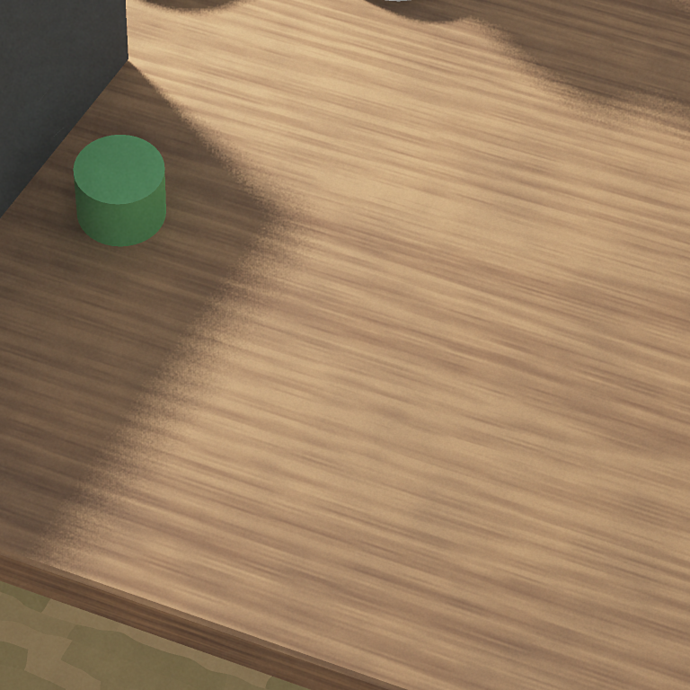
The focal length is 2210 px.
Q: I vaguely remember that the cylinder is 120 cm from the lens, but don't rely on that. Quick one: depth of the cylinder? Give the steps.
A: Real span: about 4.3 cm
Endpoints: (76, 192), (165, 188)
Span in the image = sqrt((165 - 76)^2 + (192 - 188)^2) = 89 px
Depth = focal length * real span / span in the image = 2210 * 4.3 / 89 = 106.8 cm
